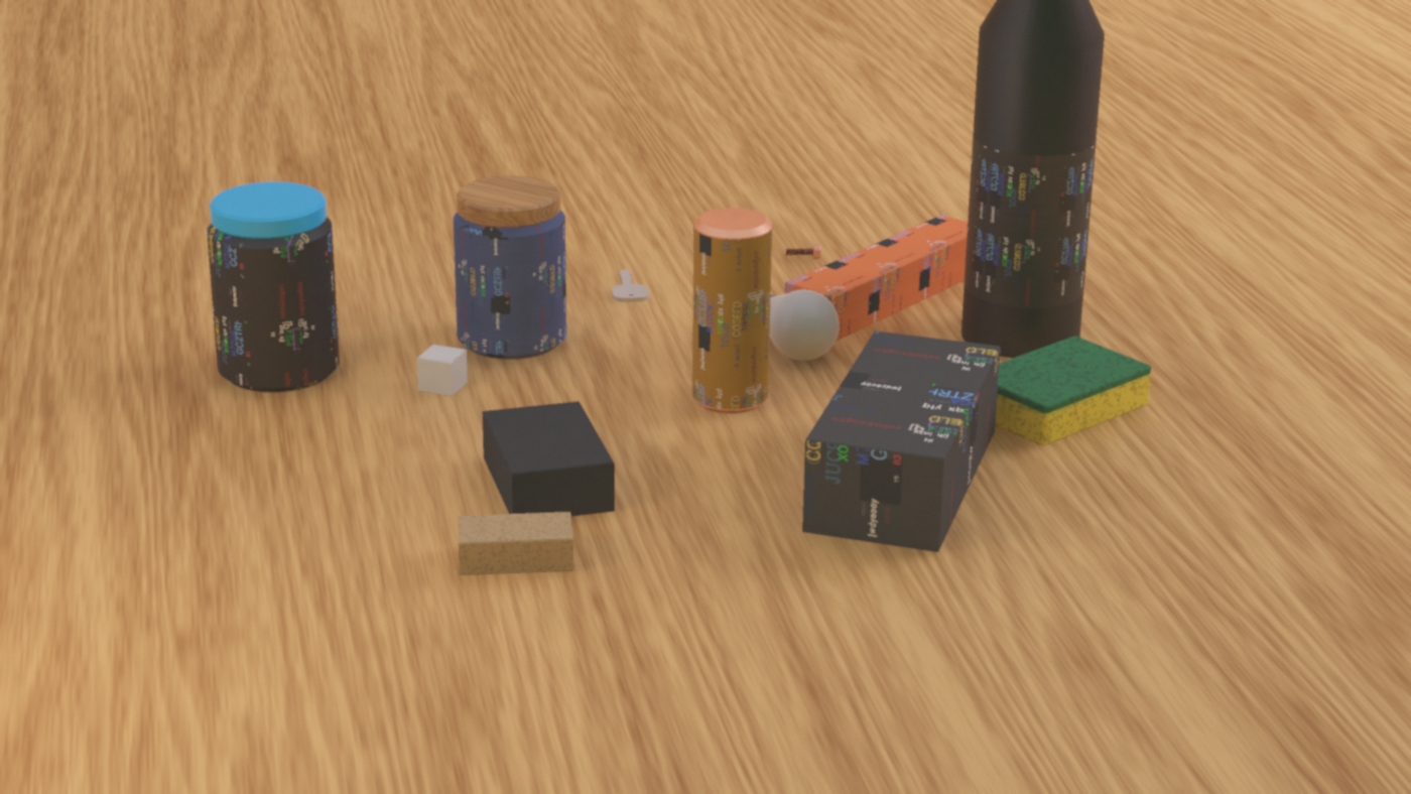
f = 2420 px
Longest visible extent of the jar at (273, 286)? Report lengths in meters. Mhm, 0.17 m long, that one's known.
0.17 m

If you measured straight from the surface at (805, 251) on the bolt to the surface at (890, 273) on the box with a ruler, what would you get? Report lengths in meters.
about 0.16 m

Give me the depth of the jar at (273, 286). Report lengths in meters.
about 1.93 m

